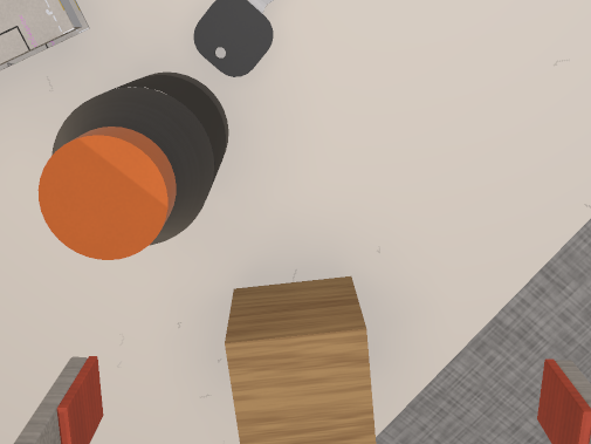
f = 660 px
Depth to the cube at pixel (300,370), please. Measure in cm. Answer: The depth is 22.5cm.
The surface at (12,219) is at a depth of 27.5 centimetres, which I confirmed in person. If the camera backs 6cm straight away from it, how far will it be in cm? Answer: That comes to 33.5cm.
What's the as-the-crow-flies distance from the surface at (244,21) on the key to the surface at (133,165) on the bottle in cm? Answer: Straight line: 11.1cm.
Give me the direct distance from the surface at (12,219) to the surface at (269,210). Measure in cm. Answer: 10.8cm
